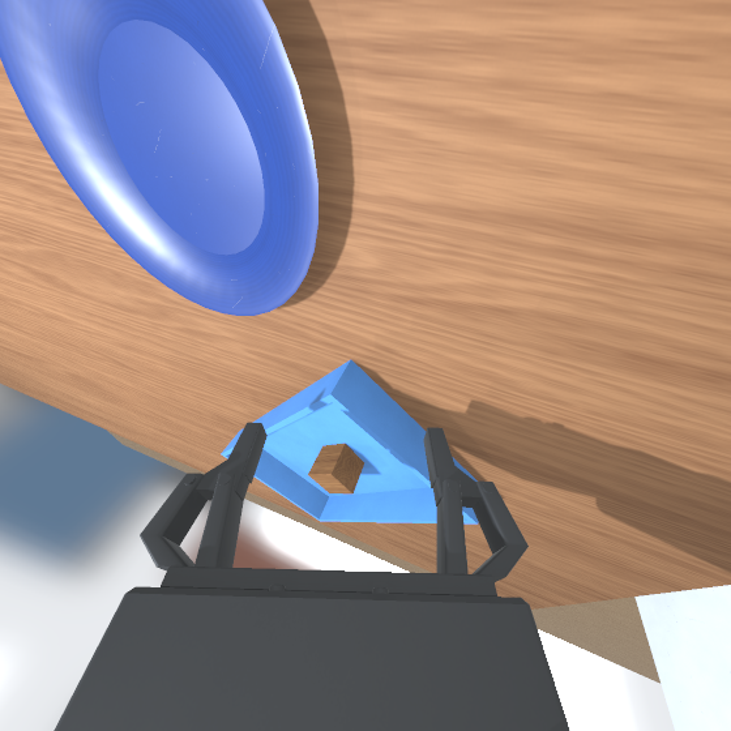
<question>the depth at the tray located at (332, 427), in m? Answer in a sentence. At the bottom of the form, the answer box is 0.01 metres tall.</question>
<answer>I'd estimate 0.233 metres.</answer>
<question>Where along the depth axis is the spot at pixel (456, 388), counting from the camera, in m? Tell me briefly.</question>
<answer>About 0.159 metres.</answer>
